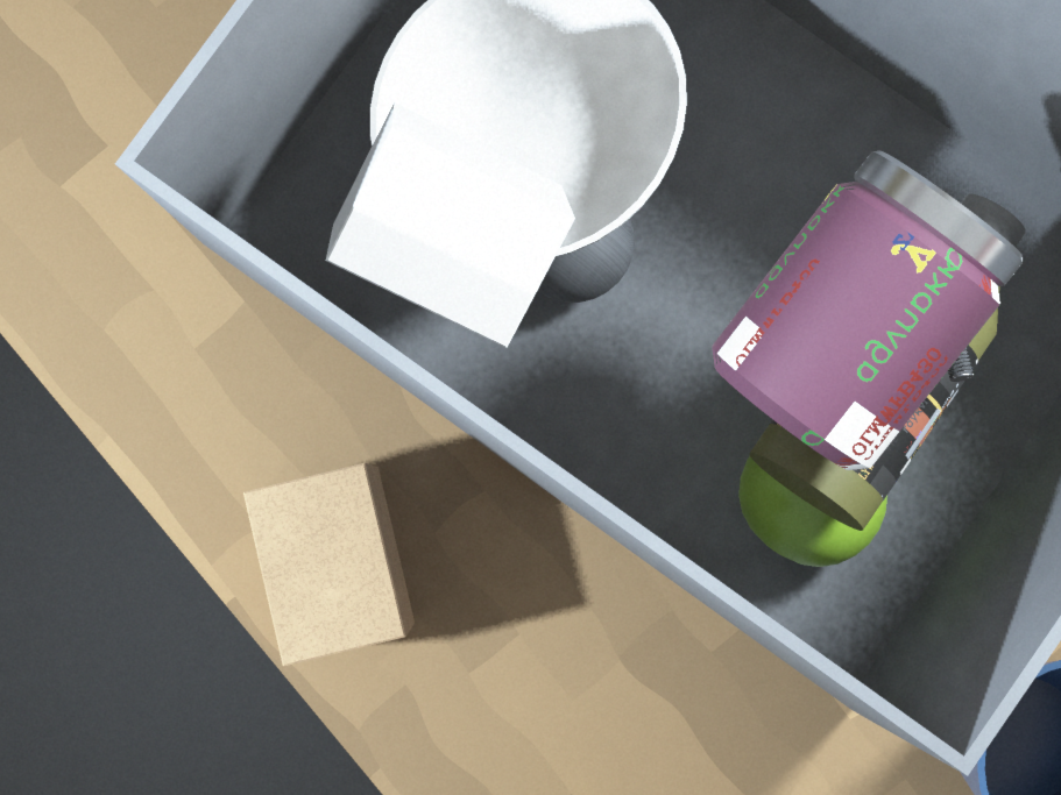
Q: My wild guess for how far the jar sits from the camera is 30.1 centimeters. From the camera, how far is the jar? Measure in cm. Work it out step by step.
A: Actual size ≈ 10.5 cm
Edge pixels: (779, 422), (953, 199)
Size in the image = √((953 − 779)² + (422 − 199)²) = 283 px
Focal length ≈ 1920 px
Depth = focal length × actual size ÷ size in the image = 1920 × 10.5 ÷ 283 = 71.2 cm
